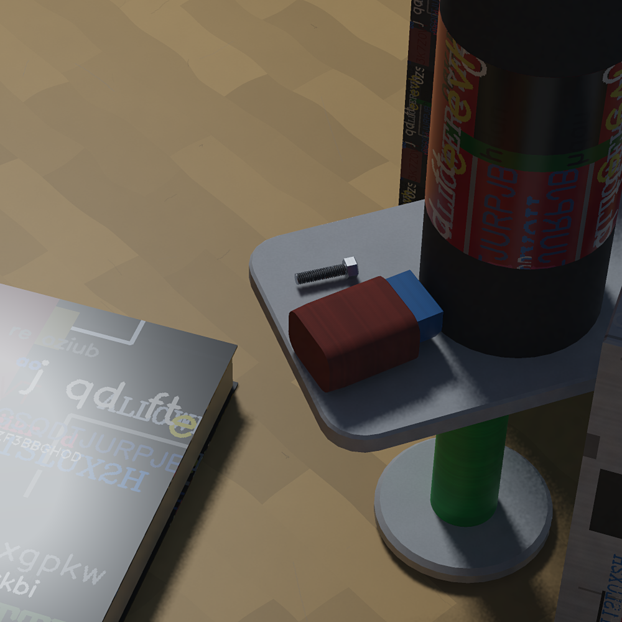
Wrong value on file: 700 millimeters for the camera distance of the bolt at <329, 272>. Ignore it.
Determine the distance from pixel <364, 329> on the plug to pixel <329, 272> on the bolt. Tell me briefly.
Looks like 43 millimeters.
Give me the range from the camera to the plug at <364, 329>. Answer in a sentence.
The camera is 632 millimeters from the plug at <364, 329>.
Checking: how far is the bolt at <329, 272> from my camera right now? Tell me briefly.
Somewhere near 669 millimeters.
